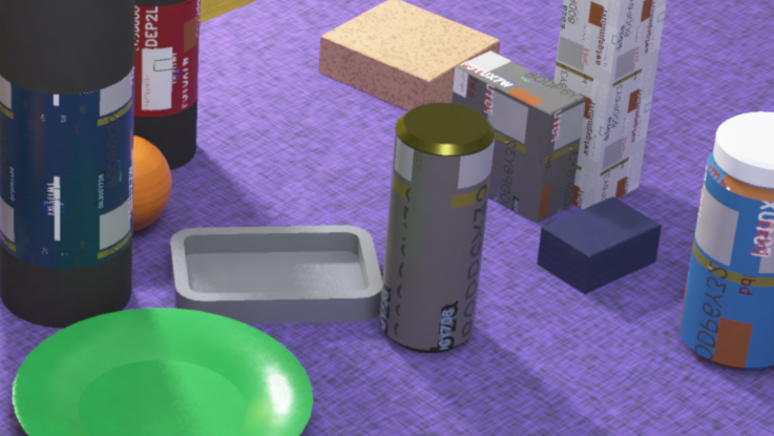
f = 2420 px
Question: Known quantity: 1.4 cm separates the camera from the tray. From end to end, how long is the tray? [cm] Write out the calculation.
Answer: 1.4 cm can't be right, so I'll go by the picture.
Depth ≈ 138.0 cm
Edges: (171, 276), (379, 273)
Span in the image = sqrt((379 - 171)^2 + (276 - 273)^2) = 208 px
True span = depth * span in the image / focal length = 138.0 * 208 / 2420 = 11.9 cm
